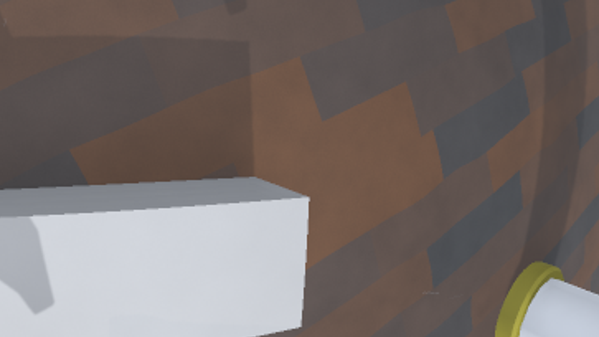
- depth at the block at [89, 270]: 12.4 cm
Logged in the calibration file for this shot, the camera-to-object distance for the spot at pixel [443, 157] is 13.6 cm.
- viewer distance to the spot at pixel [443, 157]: 13.6 cm
